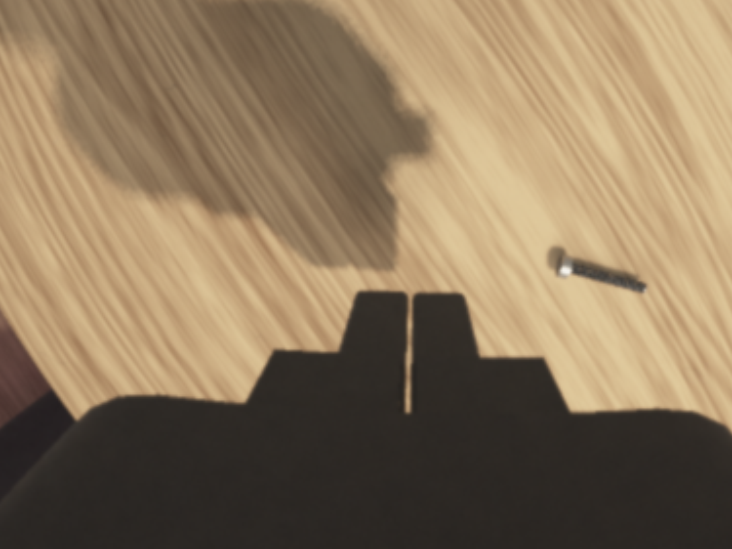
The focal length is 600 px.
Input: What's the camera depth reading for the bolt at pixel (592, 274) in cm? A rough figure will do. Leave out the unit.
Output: 18
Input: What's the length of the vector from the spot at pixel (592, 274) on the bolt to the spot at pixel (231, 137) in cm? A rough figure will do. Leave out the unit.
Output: 12
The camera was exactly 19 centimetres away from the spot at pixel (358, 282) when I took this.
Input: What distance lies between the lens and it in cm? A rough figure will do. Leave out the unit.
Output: 19
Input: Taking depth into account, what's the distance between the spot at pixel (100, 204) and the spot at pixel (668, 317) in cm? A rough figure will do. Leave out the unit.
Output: 20
